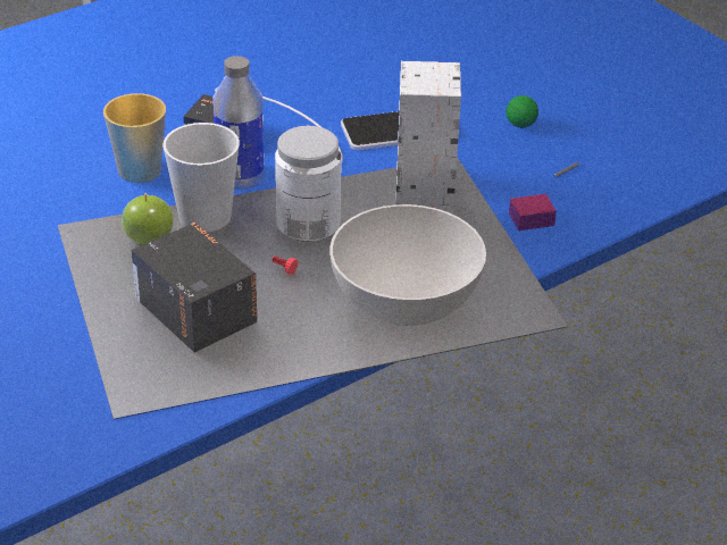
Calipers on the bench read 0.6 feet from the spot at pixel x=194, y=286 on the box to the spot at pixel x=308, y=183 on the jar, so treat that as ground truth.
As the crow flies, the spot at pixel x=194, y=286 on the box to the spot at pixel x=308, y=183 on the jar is 0.6 feet.
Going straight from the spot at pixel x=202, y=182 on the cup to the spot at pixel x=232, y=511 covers 3 feet.
